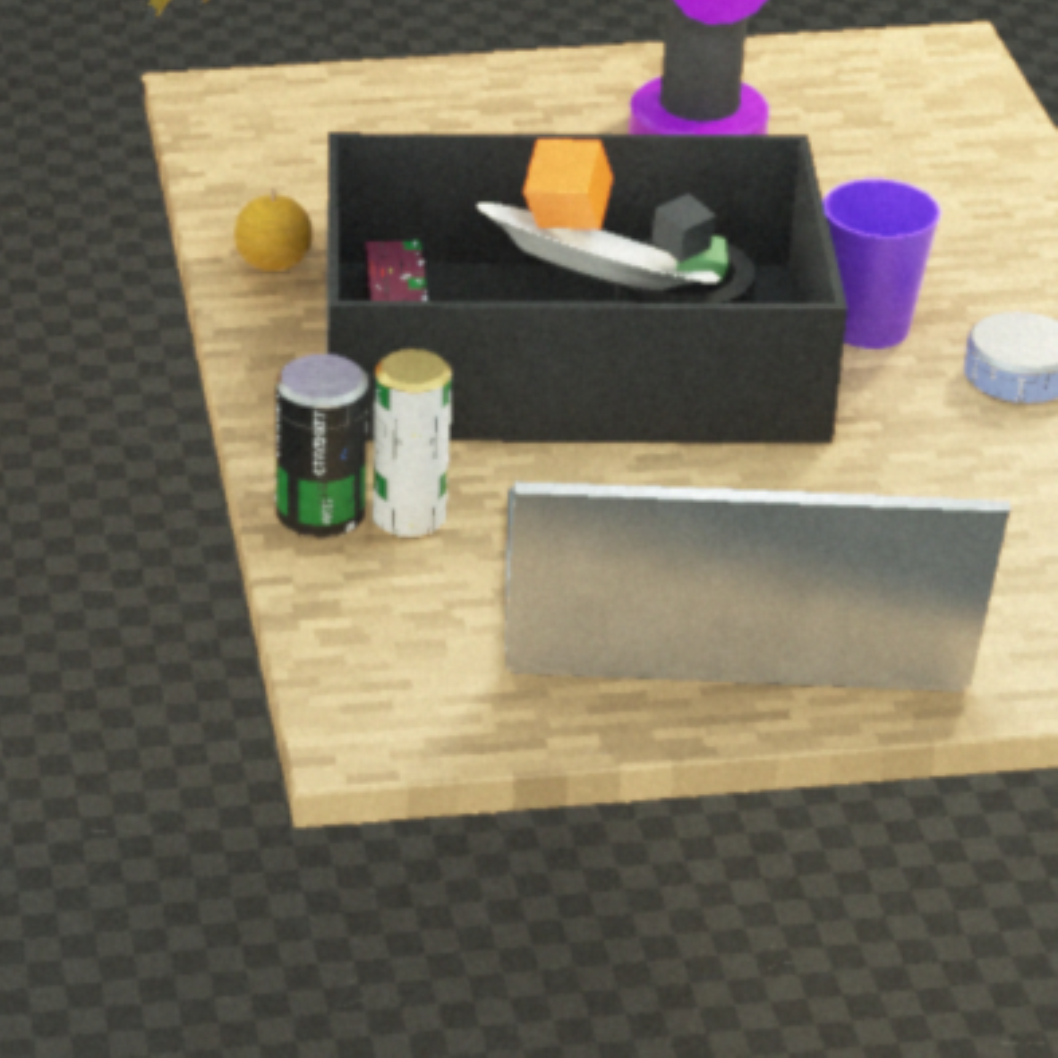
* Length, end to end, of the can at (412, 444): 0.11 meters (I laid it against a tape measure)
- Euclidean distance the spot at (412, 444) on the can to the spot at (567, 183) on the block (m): 0.25
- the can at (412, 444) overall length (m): 0.11
